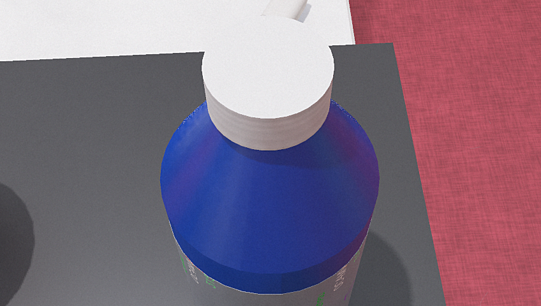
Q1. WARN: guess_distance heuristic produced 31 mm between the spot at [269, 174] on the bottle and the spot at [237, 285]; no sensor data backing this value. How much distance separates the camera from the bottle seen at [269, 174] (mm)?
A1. 161

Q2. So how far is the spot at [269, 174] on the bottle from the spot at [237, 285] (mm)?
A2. 41

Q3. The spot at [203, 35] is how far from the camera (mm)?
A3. 366

